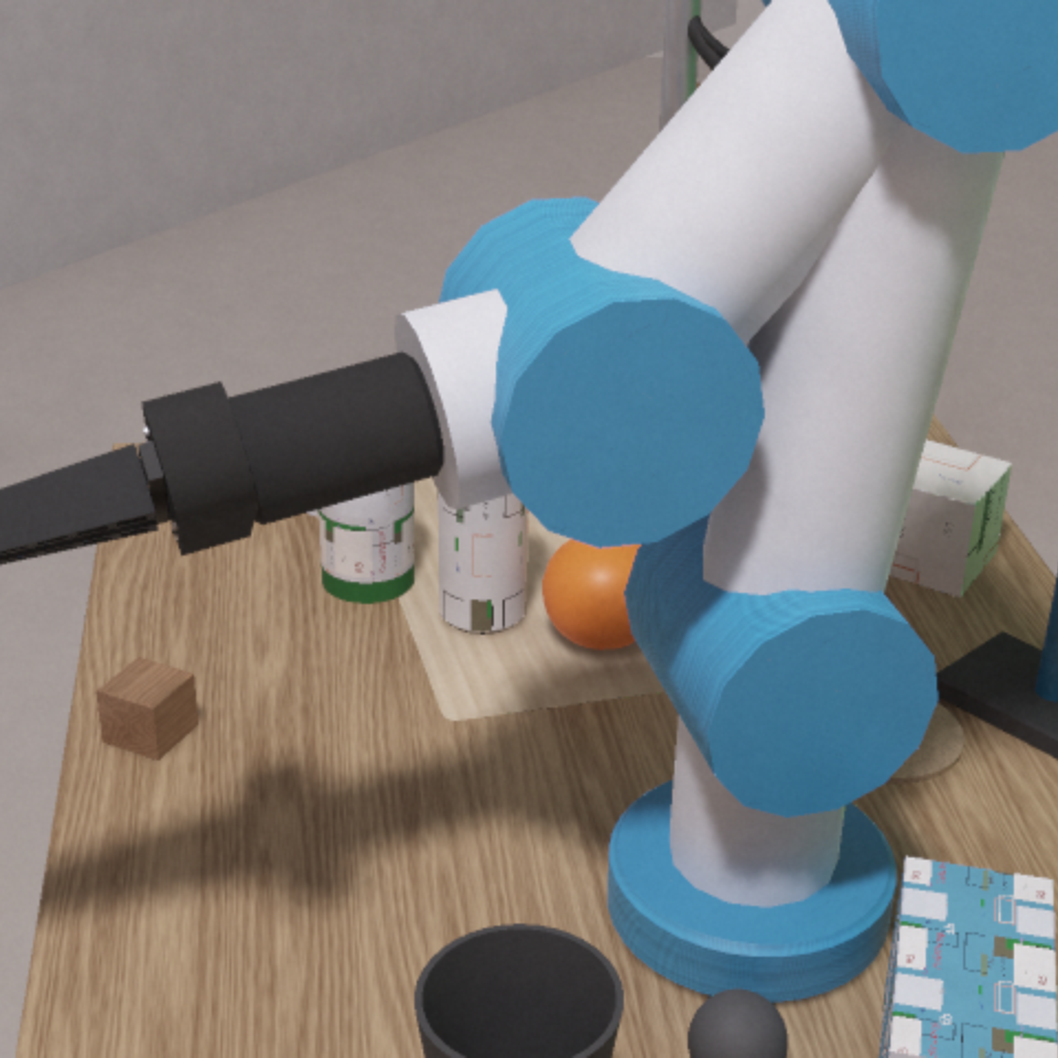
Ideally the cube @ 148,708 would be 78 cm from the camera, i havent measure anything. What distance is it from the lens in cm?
92.6 cm
